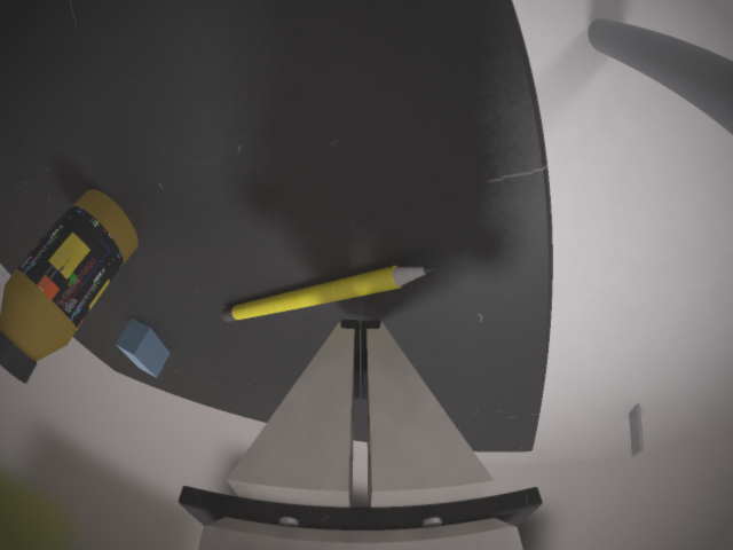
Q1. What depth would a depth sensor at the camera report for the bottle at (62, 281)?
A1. 105 millimetres

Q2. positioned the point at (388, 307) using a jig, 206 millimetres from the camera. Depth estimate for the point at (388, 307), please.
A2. 206 millimetres

